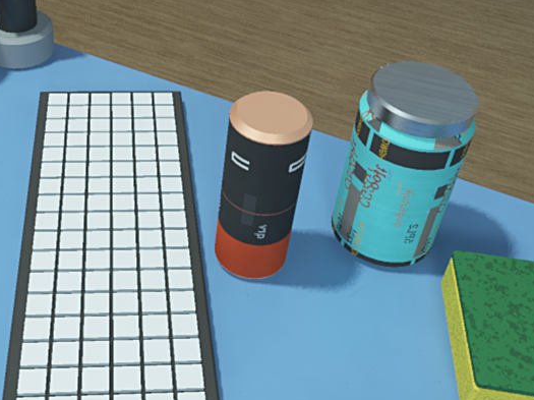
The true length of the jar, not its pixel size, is 6in.
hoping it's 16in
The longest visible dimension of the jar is 6in.
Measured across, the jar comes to 3in.
